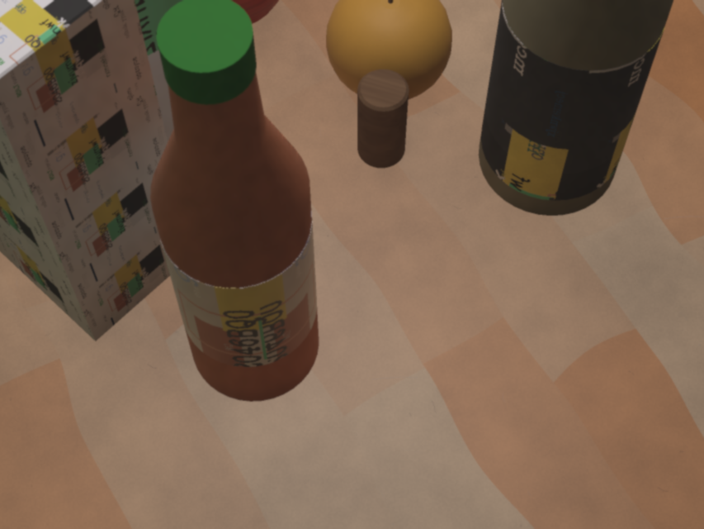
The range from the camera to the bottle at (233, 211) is 45.1 cm.
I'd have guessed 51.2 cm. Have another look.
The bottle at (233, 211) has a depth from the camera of 45.1 cm.
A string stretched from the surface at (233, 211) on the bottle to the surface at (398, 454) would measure 17.4 cm.
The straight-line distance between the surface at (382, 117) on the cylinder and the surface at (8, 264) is 19.5 cm.
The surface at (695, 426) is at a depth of 58.2 cm.
